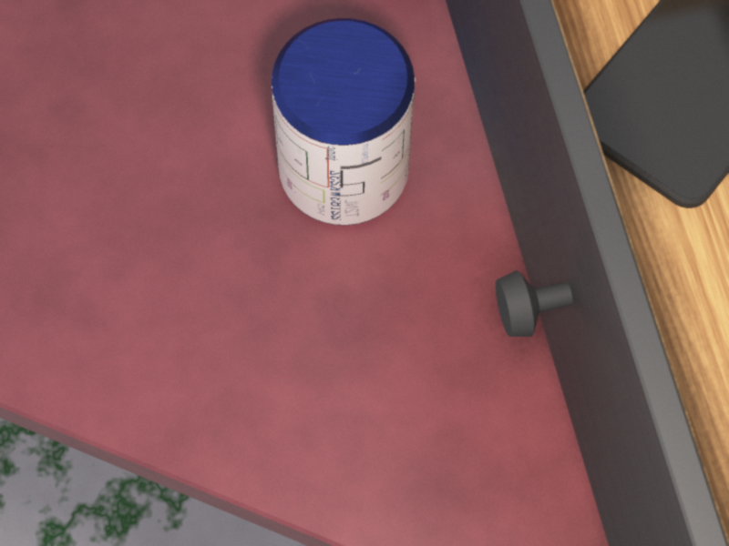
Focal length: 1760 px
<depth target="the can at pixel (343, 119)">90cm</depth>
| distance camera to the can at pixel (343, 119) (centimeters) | 90 |
